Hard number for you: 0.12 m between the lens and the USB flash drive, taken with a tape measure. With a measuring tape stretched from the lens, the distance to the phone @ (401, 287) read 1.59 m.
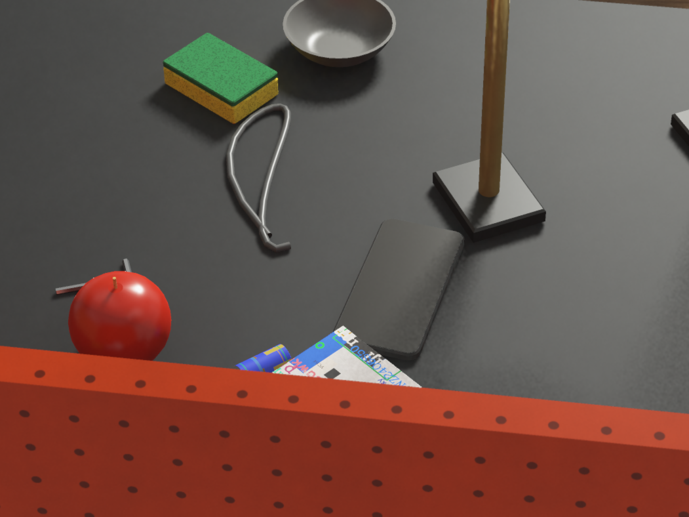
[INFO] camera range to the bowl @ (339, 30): 1.84 m.
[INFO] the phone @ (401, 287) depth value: 1.59 m.
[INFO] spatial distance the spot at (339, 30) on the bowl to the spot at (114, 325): 0.47 m.
